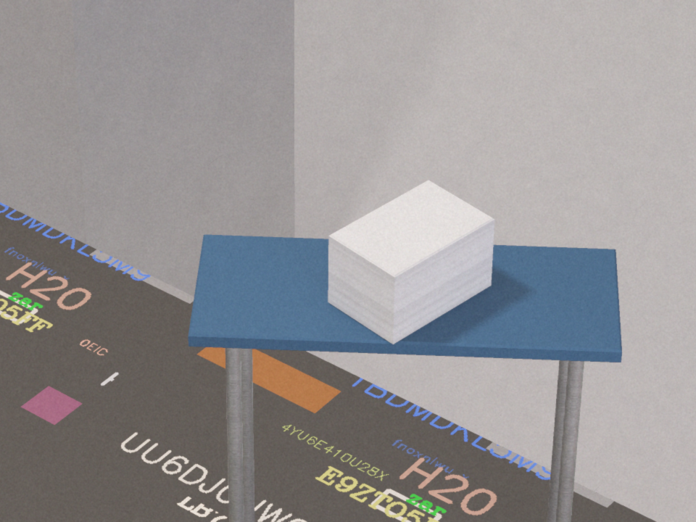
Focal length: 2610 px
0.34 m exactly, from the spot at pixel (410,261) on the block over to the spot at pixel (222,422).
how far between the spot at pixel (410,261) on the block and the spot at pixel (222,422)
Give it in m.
Straight line: 0.34 m.
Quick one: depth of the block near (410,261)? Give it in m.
It's 1.27 m away.
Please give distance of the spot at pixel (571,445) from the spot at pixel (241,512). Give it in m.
0.18 m
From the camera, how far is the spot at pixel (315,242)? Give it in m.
Depth: 1.35 m.
